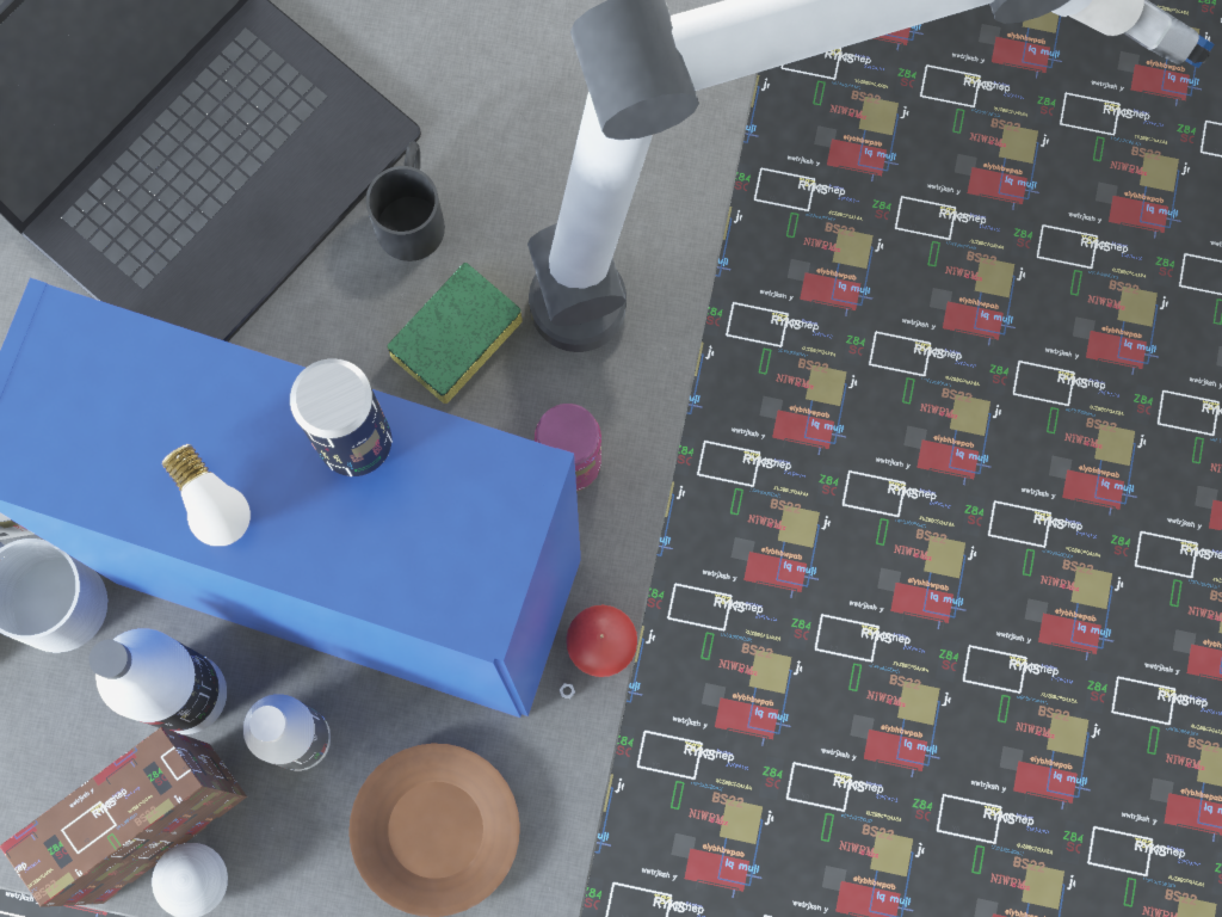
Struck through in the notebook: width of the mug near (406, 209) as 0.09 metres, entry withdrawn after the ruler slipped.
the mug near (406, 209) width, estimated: 0.07 metres
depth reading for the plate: 1.83 metres
